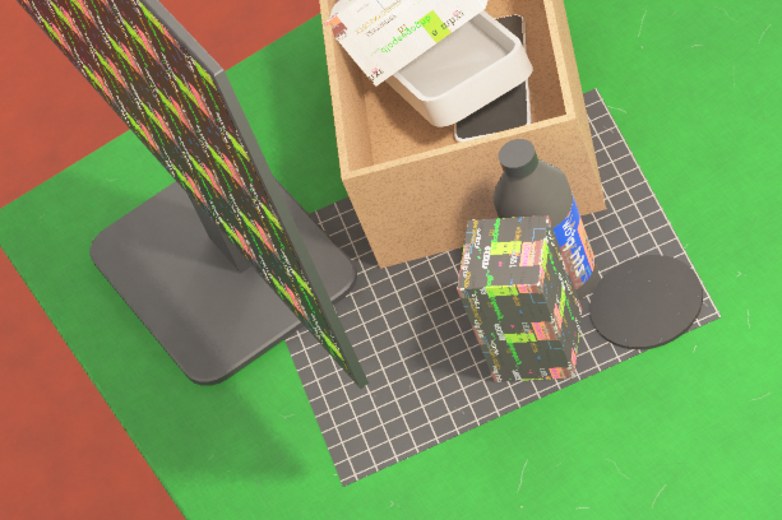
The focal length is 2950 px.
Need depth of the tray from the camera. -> 2.59 metres
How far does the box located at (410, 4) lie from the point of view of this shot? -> 2.54 metres
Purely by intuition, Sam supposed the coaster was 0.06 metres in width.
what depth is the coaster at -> 2.42 metres
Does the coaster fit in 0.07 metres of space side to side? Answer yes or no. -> No
